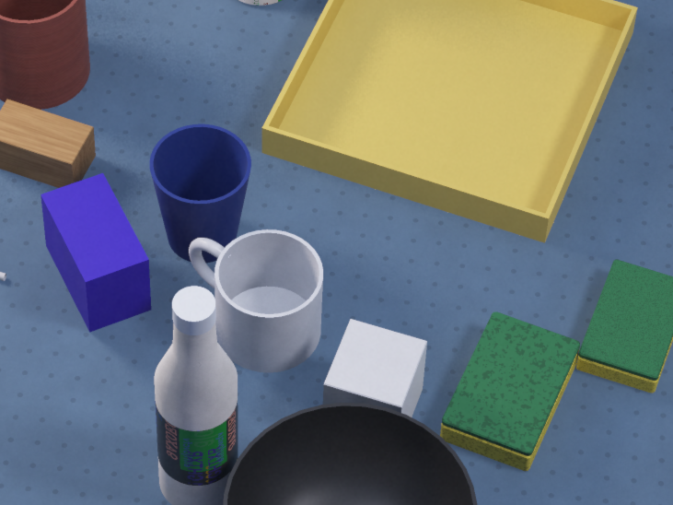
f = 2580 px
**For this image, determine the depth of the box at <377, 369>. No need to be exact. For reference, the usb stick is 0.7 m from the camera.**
Along the camera's viewing axis, the box at <377, 369> is 2 m out.

